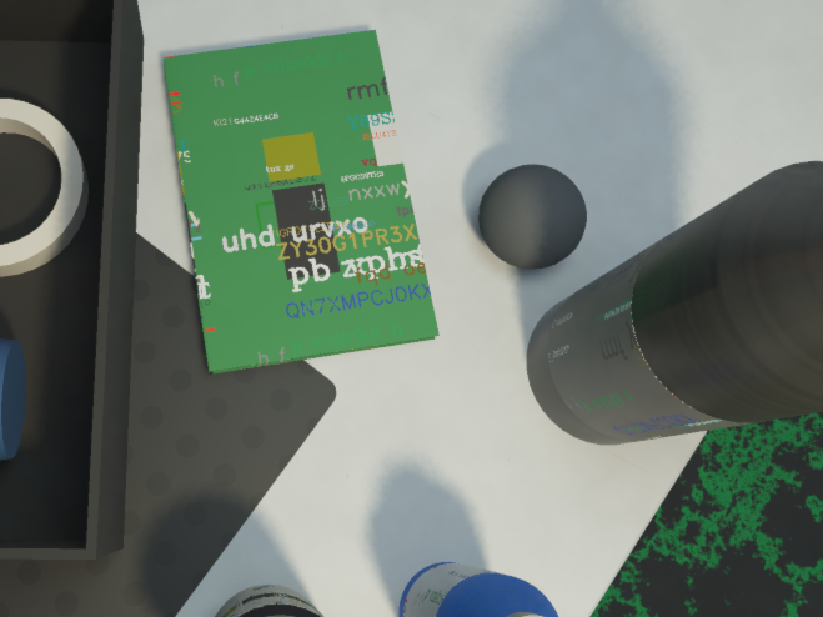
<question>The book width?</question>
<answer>~130mm</answer>
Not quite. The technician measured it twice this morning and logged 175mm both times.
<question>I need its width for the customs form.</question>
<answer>175mm</answer>
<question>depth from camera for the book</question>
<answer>~786mm</answer>
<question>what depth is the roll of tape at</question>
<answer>~764mm</answer>
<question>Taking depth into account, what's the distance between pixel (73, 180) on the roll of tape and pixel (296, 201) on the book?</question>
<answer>~173mm</answer>
